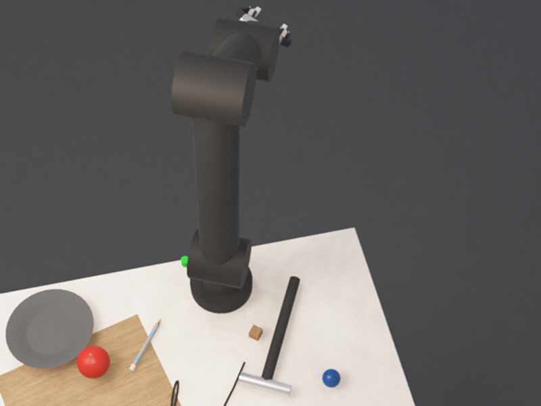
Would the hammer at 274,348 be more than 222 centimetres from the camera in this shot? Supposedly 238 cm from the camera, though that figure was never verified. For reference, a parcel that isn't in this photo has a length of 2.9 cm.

No.

